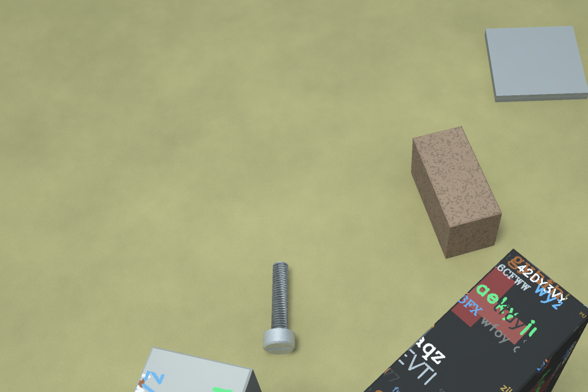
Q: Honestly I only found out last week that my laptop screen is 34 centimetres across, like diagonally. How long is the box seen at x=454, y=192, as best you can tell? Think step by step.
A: Depth ≈ 50.1 cm
Edge pixels: (432, 133), (479, 249)
Apparent size = √((479 - 432)² + (249 - 133)²) = 125 px
Focal length ≈ 780 px
Real size = depth × apparent size / focal length = 50.1 × 125 / 780 = 8.0 cm
